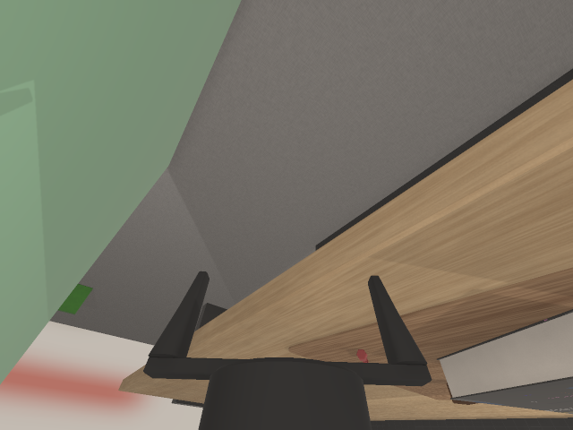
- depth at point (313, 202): 1.316 m.
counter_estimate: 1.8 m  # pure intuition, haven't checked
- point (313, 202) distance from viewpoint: 1.316 m.
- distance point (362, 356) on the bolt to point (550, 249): 0.186 m.
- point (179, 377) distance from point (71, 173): 0.369 m.
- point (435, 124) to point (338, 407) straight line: 1.168 m.
